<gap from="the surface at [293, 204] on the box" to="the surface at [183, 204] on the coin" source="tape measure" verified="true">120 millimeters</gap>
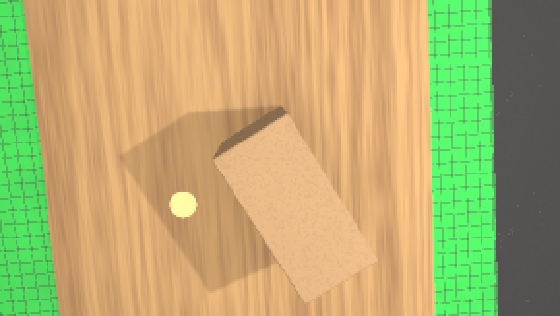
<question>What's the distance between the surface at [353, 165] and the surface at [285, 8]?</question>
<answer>I get 125 millimeters.</answer>
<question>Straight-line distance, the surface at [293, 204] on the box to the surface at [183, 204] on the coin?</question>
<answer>120 millimeters</answer>
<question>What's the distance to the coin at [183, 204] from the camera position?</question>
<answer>394 millimeters from the camera.</answer>
